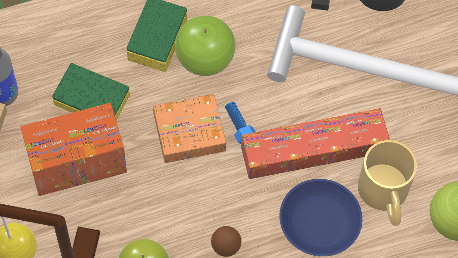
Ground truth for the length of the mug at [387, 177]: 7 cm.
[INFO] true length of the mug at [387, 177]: 7 cm
